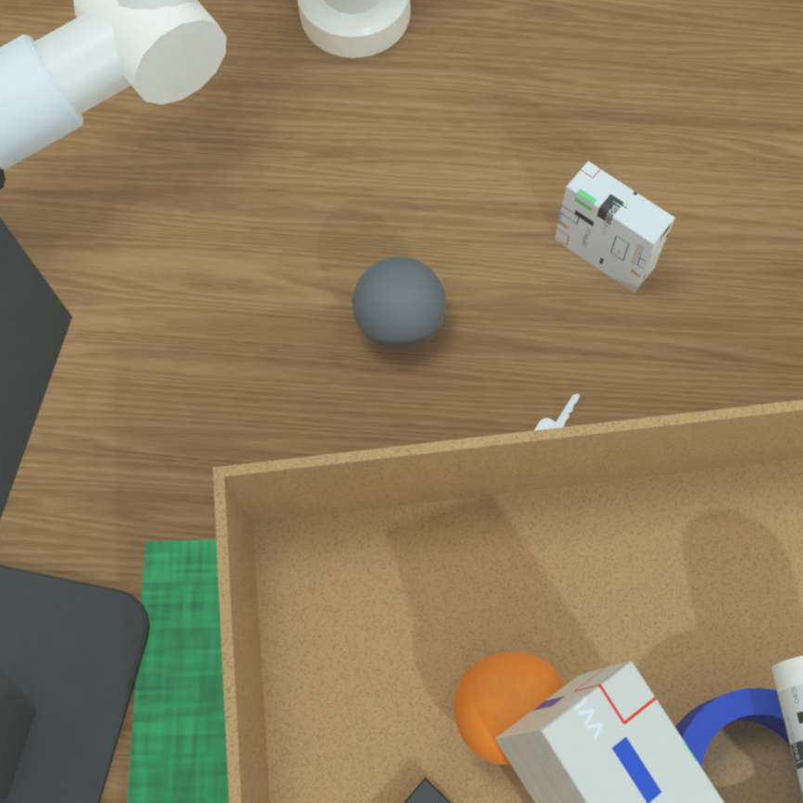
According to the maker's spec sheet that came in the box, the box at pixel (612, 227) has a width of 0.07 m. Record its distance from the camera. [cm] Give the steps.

Physical size ≈ 7.0 cm (your figure)
Endpoints: (564, 196), (658, 257)
Size in pixels = √((658 - 564)² + (257 - 196)²) = 112 px
Focal length ≈ 1140 px
Depth = focal length × physical size / size in pixels = 1140 × 7.0 / 112 = 71.2 cm
